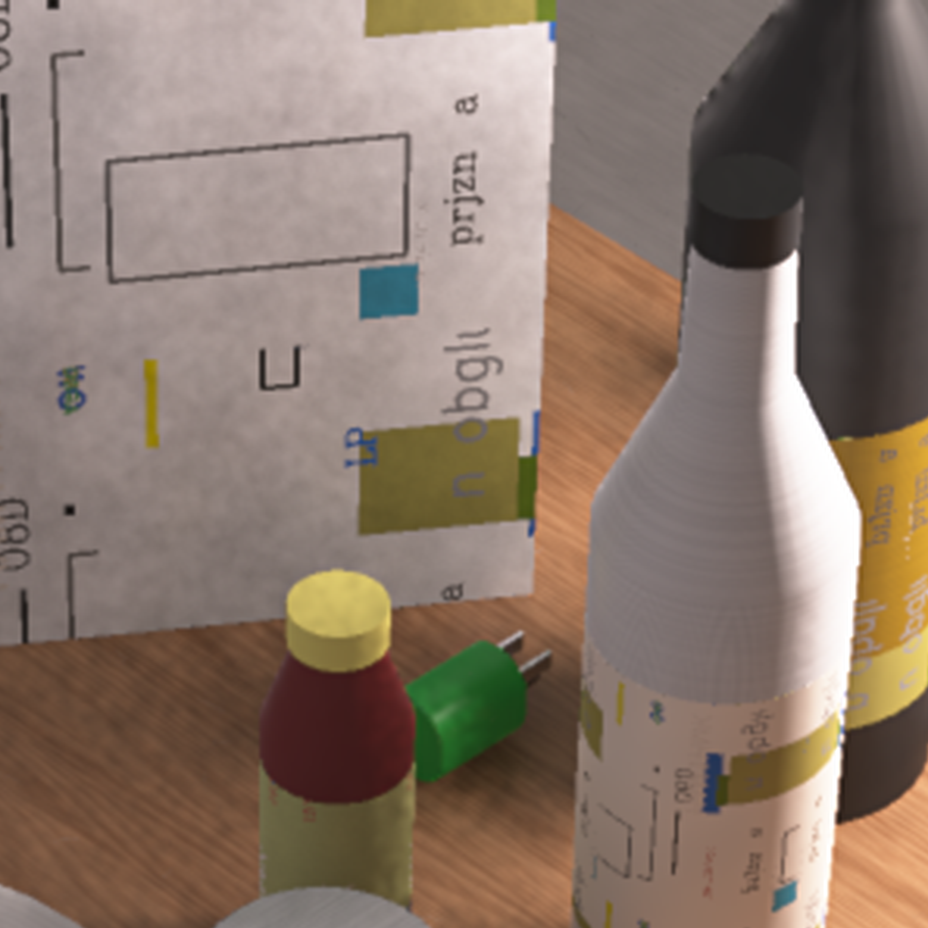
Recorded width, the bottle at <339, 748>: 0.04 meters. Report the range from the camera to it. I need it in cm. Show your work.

Real span = 4.0 cm (your figure)
Edge pixels: (260, 742), (414, 742)
Span in pixels = 414 - 260 = 154 px
Focal length ≈ 5520 px
Depth = focal length · real span / span in pixels = 5520 · 4.0 / 154 = 143.4 cm
